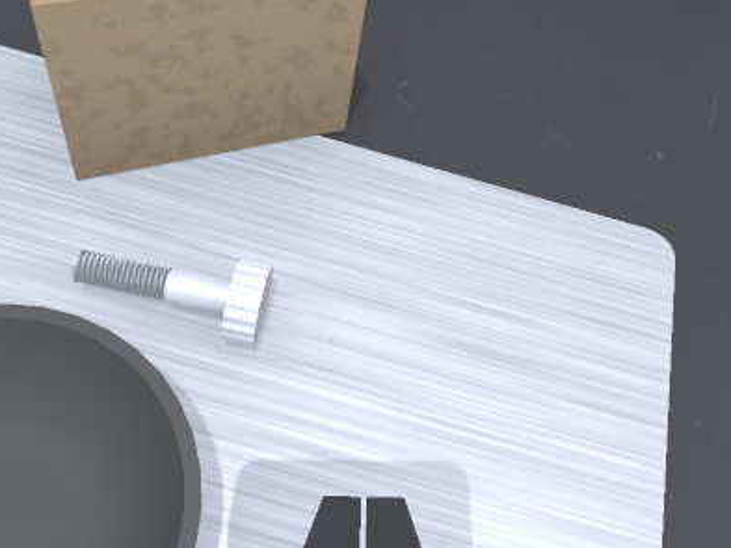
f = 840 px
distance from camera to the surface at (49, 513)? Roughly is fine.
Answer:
About 17 cm
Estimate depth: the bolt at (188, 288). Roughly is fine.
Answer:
About 19 cm
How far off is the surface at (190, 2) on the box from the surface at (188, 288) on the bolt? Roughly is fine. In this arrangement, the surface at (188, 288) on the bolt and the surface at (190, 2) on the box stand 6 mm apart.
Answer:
Roughly 6 cm. The 6 mm figure must have the wrong number or unit.
